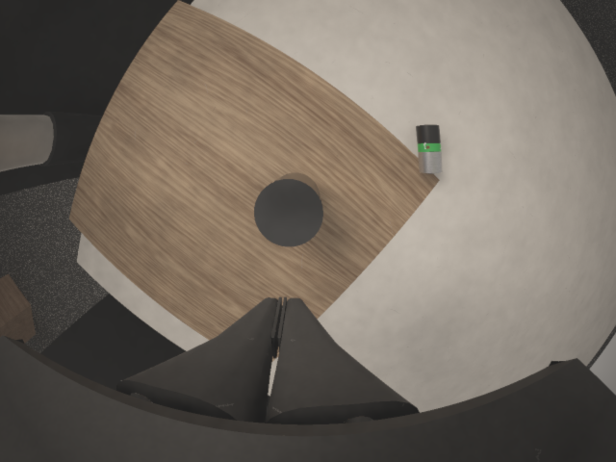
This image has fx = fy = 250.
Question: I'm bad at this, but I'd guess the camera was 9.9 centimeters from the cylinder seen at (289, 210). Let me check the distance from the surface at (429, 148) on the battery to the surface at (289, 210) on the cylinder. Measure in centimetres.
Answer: 15.6 centimeters

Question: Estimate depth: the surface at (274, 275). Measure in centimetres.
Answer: 29 centimeters

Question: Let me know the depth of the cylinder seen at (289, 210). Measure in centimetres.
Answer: 18.5 centimeters

